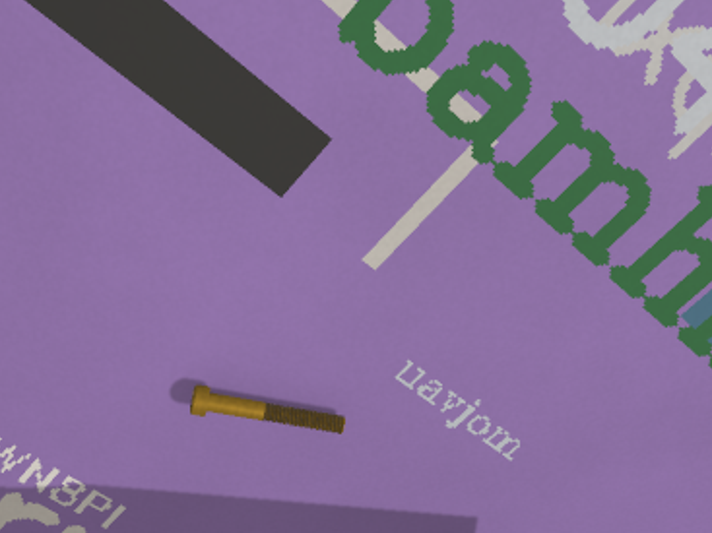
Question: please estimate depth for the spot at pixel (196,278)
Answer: 0.12 metres.

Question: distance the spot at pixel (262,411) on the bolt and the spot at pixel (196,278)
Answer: 0.02 metres.

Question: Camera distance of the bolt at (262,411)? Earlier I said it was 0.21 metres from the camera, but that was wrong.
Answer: 0.13 metres.

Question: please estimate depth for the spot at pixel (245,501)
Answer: 0.14 metres.

